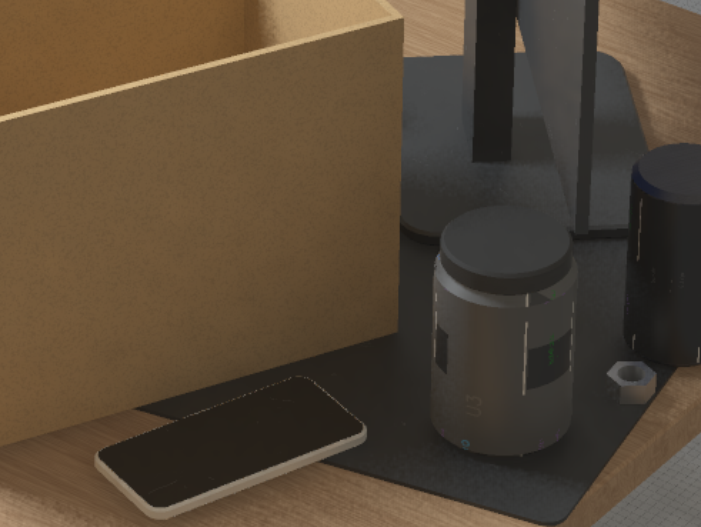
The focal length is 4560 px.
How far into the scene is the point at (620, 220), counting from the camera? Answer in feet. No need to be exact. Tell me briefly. The point at (620, 220) sits 9 ft from the camera.
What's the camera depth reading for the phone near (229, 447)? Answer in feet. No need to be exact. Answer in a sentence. The camera is separated from the phone near (229, 447) by 9 ft.
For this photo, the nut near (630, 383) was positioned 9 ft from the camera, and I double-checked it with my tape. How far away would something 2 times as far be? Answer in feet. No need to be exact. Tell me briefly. That would be 18 ft.
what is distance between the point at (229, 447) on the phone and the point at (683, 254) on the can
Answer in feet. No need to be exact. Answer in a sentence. As the crow flies, the point at (229, 447) on the phone to the point at (683, 254) on the can is 1 ft.
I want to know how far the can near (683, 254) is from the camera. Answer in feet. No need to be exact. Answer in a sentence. The distance between the lens and the can near (683, 254) is 9 ft.
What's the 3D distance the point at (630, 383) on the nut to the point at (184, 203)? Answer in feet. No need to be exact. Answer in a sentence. The straight-line distance between the point at (630, 383) on the nut and the point at (184, 203) is 1 ft.
